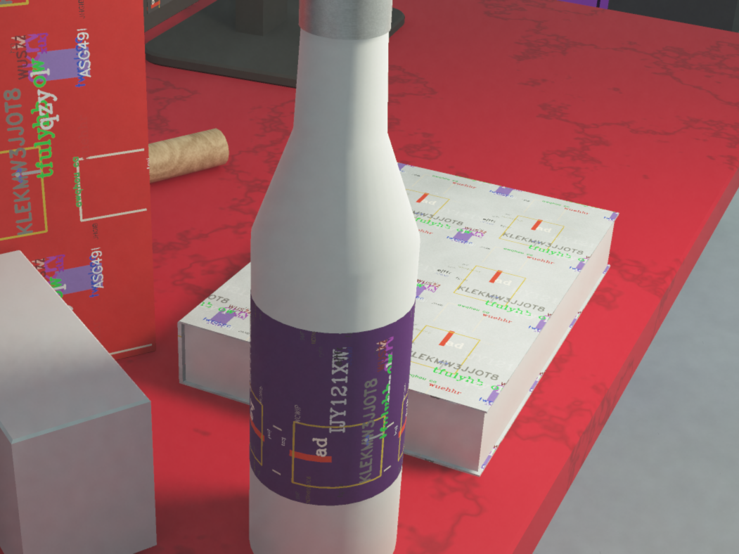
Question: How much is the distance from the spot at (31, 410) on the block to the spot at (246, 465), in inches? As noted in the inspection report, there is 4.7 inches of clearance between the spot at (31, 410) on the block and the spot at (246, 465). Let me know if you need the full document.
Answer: 4.7 inches

